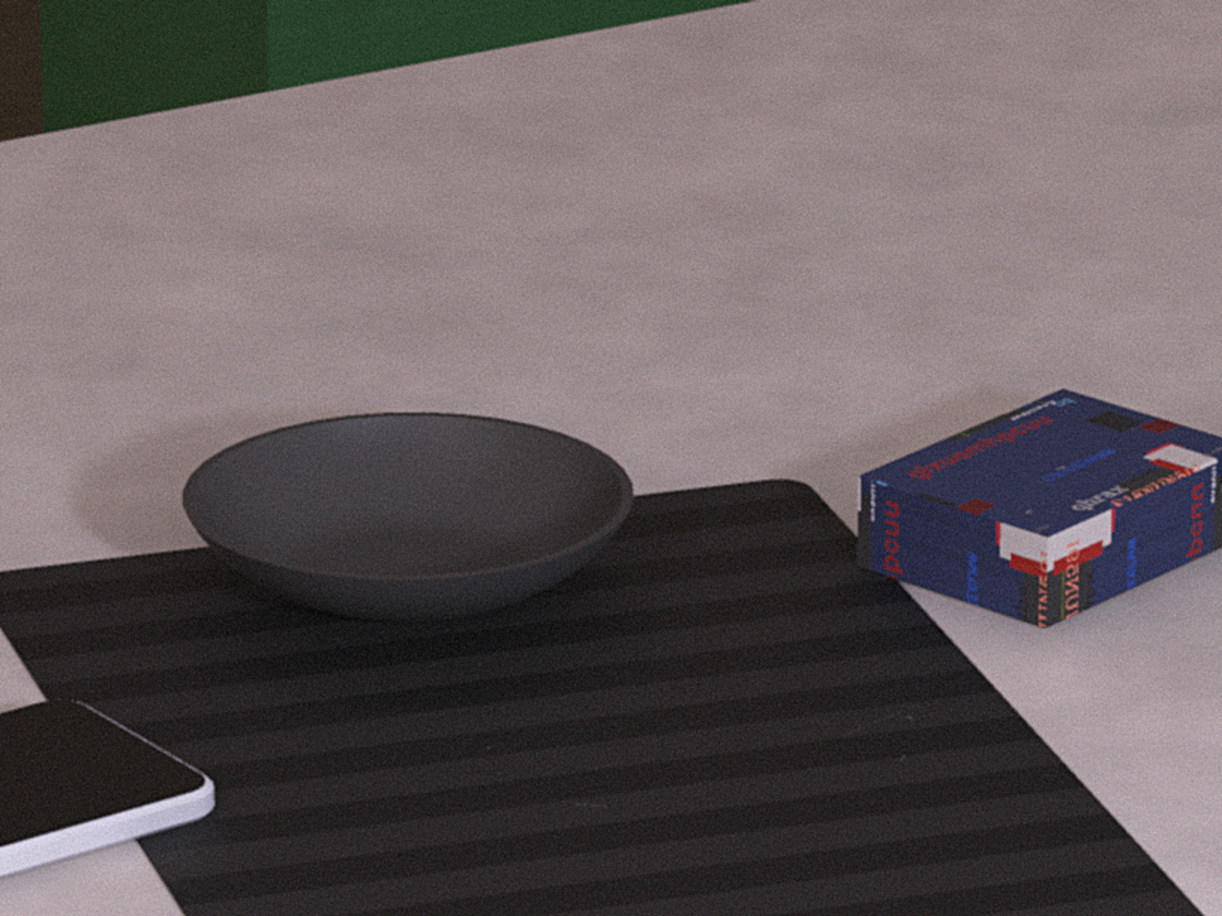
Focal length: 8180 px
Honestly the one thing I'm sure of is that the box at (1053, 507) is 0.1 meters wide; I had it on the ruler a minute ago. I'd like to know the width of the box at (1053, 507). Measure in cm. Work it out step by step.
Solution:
Physical span ≈ 10.0 cm (as stated)
Answer: 10.0 cm
